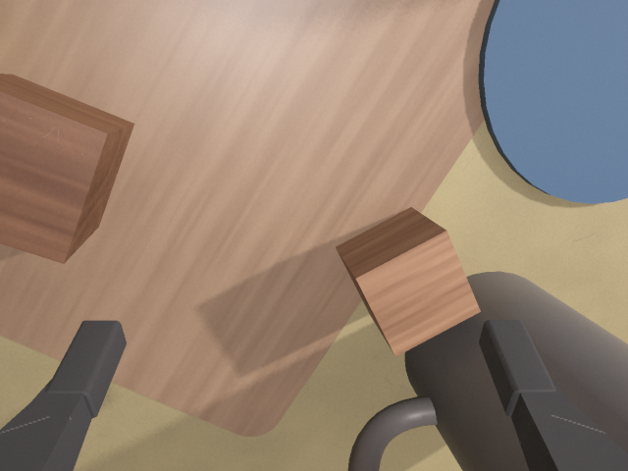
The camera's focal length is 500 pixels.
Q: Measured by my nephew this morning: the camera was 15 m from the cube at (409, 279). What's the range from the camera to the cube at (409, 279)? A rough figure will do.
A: I think there's been a mix-up: it looks like 15 centimeters, not 15 m.
